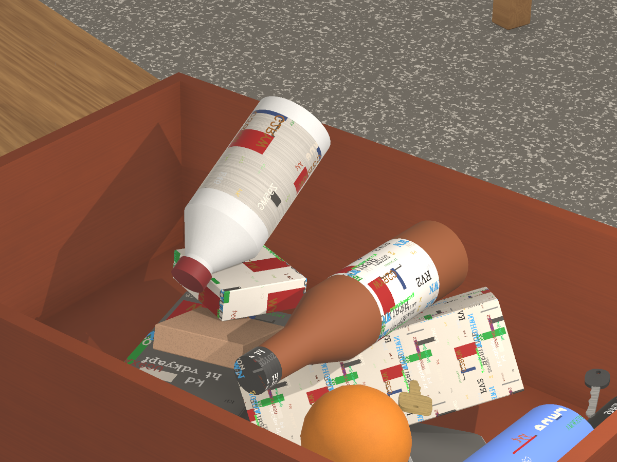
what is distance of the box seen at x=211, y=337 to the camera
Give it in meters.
About 1.46 m.
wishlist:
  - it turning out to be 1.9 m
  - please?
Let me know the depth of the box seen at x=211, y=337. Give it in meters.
About 1.46 m.
